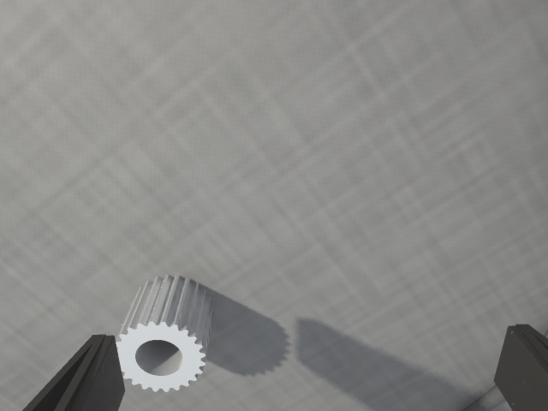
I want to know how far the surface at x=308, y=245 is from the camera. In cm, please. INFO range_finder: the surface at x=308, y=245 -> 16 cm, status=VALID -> 16
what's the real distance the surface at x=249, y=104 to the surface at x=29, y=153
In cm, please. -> 7.4
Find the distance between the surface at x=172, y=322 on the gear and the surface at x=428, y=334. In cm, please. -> 10.5
